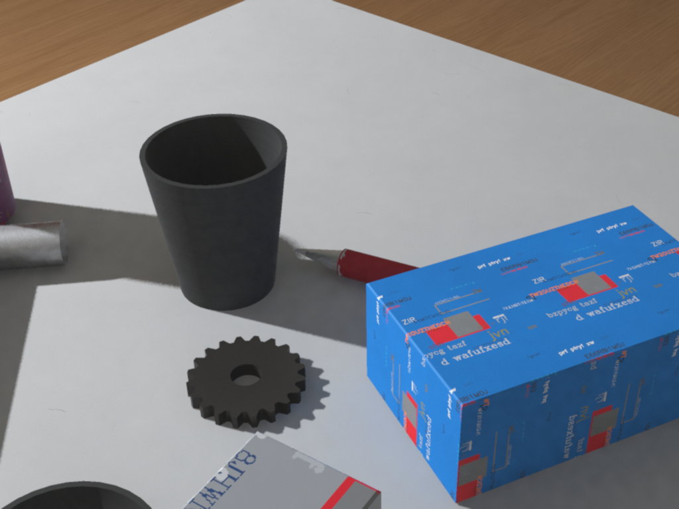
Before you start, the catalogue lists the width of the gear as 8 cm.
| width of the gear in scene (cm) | 8 |
